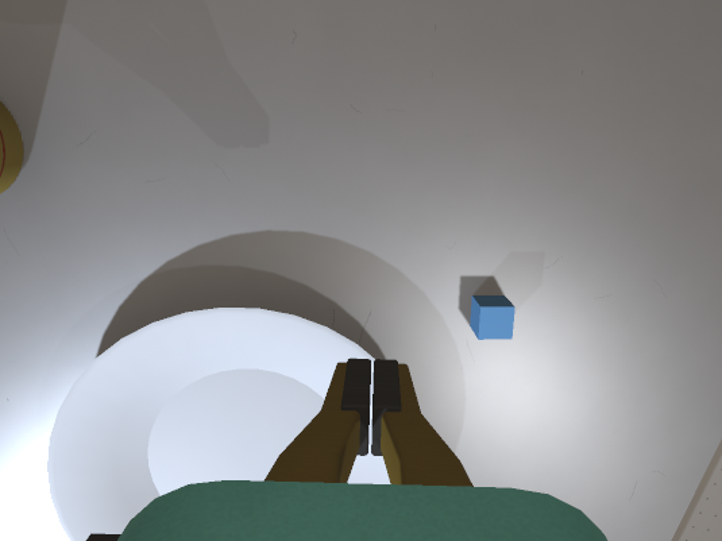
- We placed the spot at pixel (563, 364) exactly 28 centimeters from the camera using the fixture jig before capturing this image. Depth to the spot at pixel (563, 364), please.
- 28 centimeters
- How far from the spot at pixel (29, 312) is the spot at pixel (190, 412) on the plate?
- 9.5 centimeters
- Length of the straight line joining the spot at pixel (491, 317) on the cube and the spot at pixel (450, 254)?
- 3.8 centimeters
